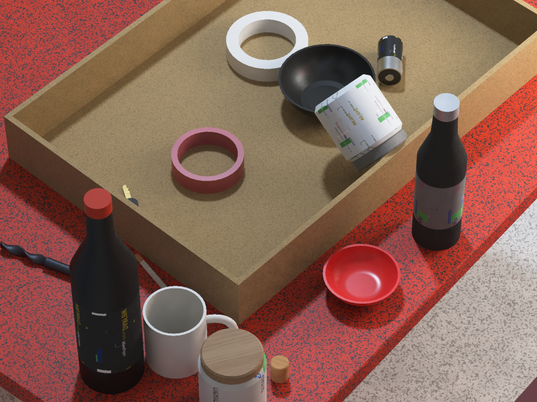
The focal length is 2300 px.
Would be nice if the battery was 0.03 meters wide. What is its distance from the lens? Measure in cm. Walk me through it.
True size ≈ 3.2 cm
Edges: (377, 60), (402, 61)
Size in the image = sqrt((402 - 377)^2 + (61 - 60)^2) = 25 px
Depth = focal length * true size / size in the image = 2300 * 3.2 / 25 = 294.4 cm
